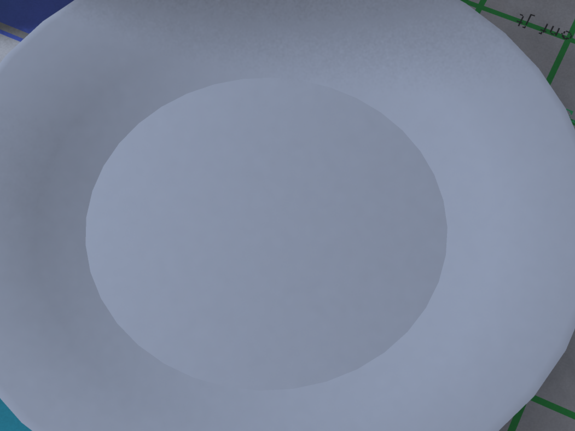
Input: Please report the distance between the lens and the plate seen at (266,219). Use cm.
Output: around 44.8 centimetres
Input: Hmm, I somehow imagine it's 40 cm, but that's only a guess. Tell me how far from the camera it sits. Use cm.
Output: around 44.8 centimetres
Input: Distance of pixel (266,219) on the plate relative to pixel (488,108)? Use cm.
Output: around 9.3 centimetres
